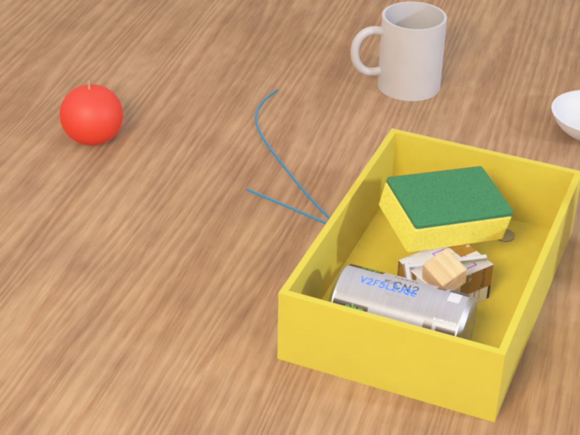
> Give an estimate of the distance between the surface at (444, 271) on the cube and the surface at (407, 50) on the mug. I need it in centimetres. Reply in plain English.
Around 42.3 cm.
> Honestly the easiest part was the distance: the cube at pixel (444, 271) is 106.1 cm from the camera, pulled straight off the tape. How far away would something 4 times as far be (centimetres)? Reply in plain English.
It works out to 424.4 cm.
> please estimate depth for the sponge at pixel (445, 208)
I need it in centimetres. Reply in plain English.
111.1 cm.
